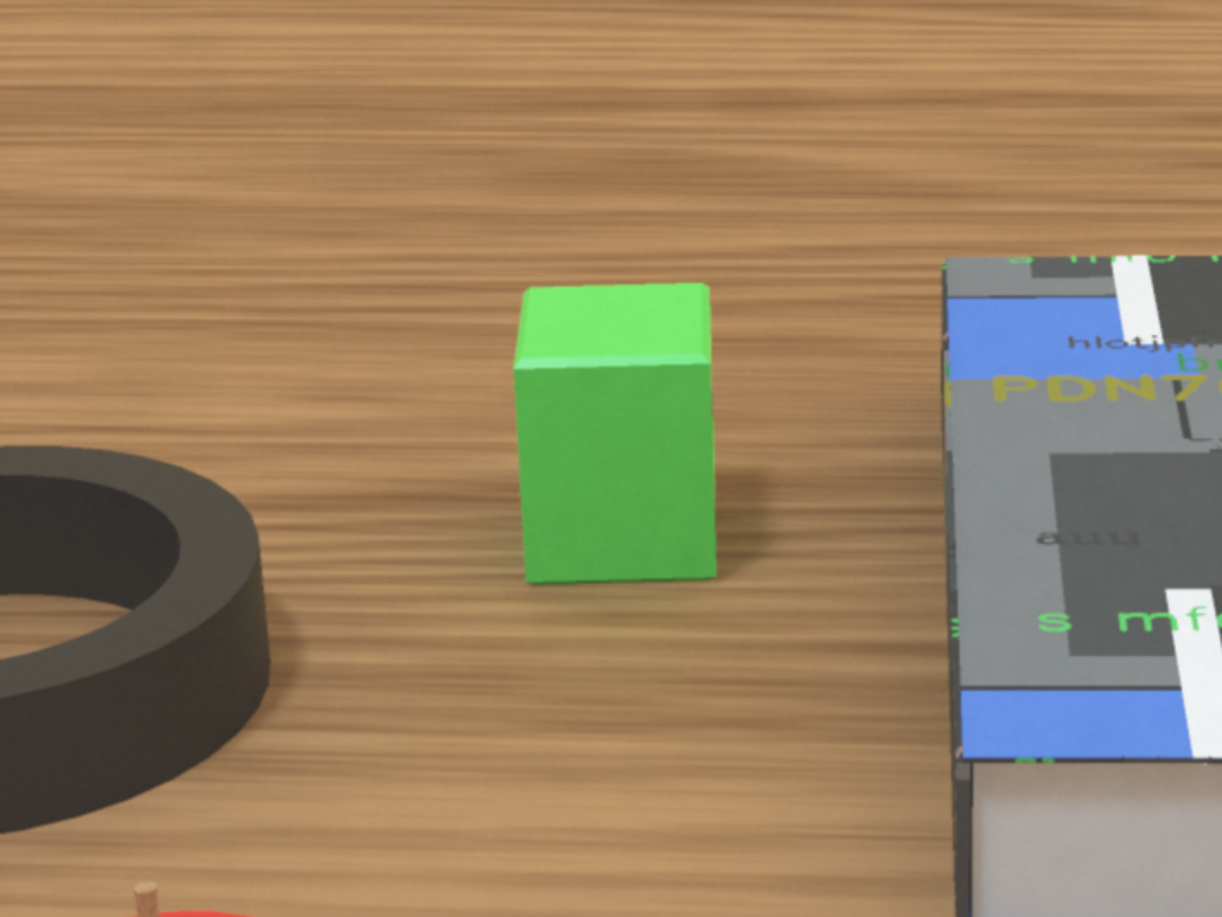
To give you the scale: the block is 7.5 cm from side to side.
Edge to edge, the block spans 7.5 cm.
